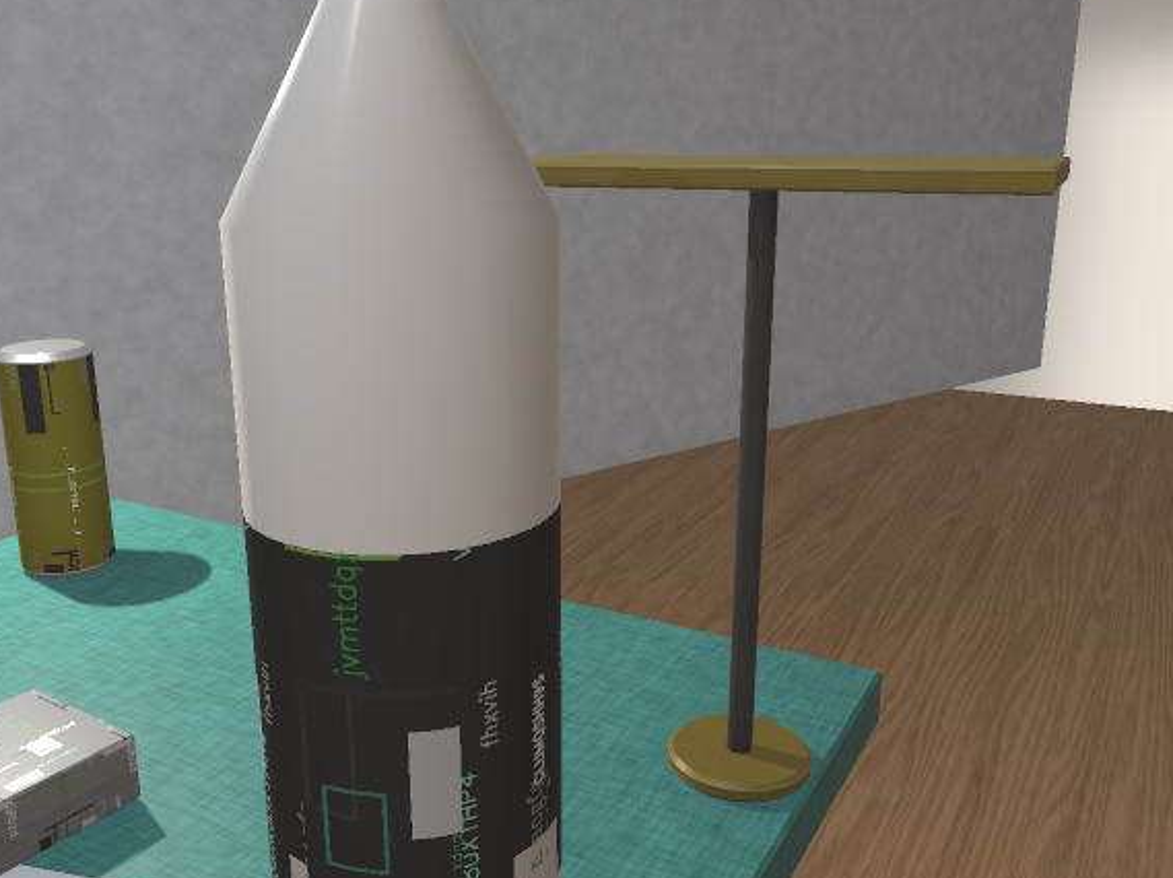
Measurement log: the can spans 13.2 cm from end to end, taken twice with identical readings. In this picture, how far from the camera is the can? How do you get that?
True size = 13.2 cm (as stated)
Opposite edges: (41, 341), (73, 576)
Apparent size = √((73 − 41)² + (576 − 341)²) = 237 px
Focal length ≈ 1140 px
Depth = focal length × true size ÷ apparent size = 1140 × 13.2 ÷ 237 = 63.5 cm
